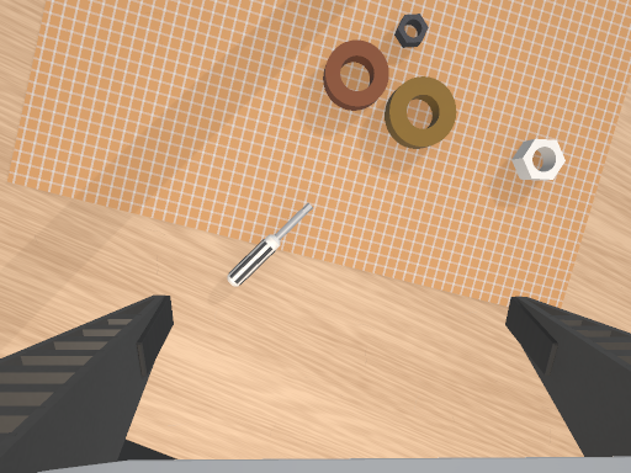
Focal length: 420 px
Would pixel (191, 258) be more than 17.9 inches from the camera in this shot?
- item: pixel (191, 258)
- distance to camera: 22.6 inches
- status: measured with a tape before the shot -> yes
